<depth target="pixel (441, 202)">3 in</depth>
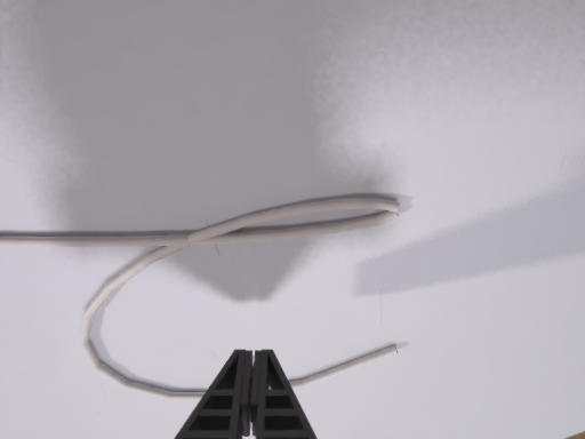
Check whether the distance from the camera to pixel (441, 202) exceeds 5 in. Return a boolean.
false
